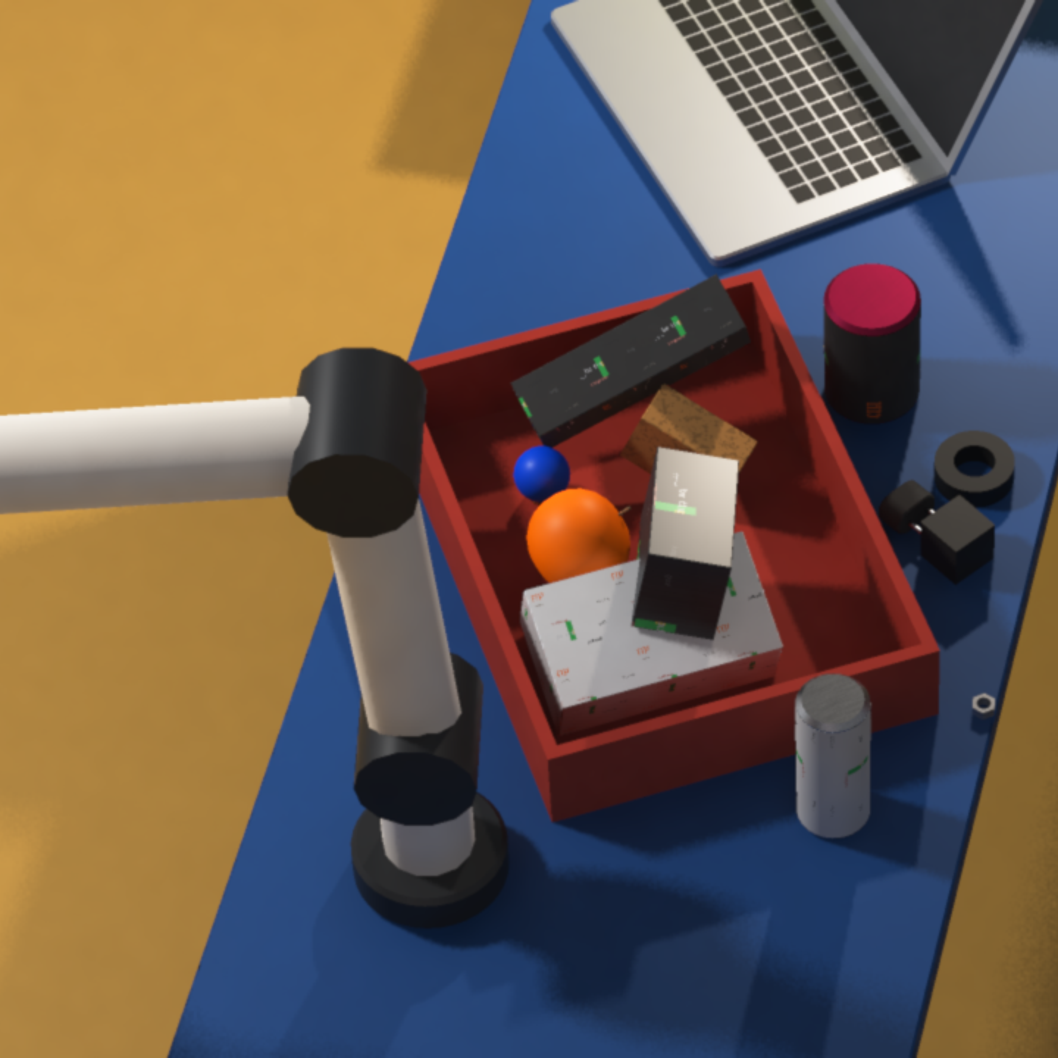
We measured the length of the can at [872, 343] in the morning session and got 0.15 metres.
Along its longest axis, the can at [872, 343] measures 0.15 metres.
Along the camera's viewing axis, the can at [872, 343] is 5.16 metres out.
